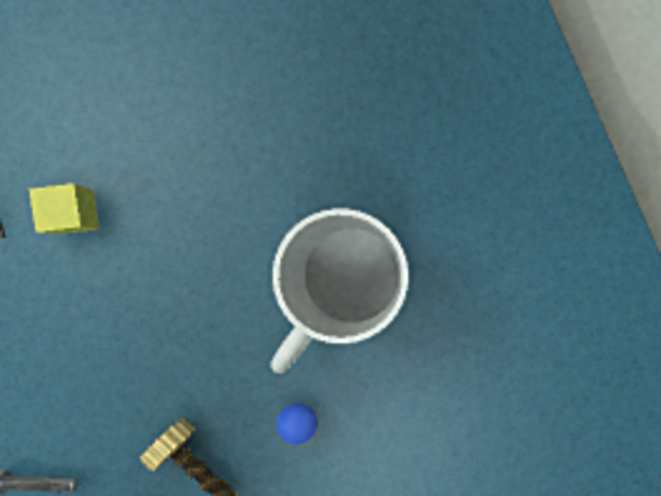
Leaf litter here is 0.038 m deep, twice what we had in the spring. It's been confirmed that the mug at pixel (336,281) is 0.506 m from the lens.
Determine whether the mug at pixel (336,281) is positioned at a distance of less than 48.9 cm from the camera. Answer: No.
